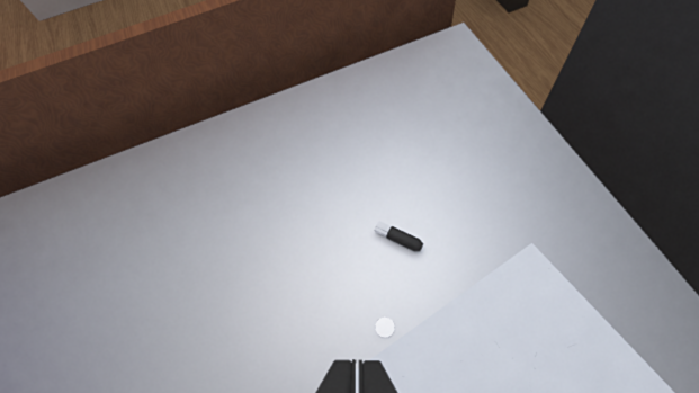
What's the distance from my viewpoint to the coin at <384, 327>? 40.6cm
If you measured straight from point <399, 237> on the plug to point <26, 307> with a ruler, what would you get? 41.4cm
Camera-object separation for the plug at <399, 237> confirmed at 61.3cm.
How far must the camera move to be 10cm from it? 51.3cm
